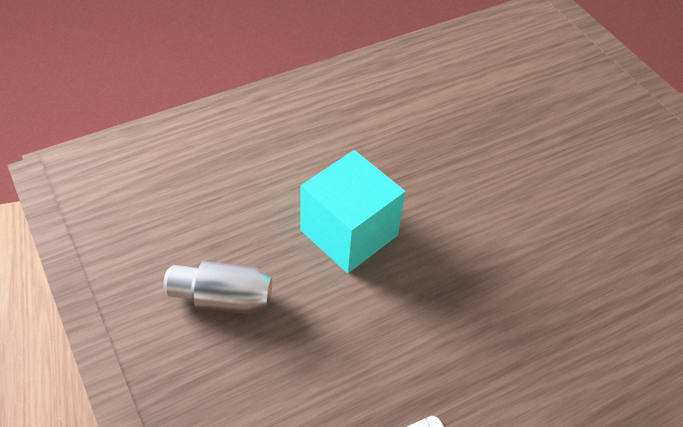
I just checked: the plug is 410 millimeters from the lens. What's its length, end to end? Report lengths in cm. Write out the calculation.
Depth ≈ 41.0 cm (given)
Edge pixels: (163, 280), (271, 293)
Size in pixels = √((271 - 163)² + (293 - 280)²) = 109 px
Focal length ≈ 750 px
True size = depth × size in pixels / focal length = 41.0 × 109 / 750 = 6.0 cm
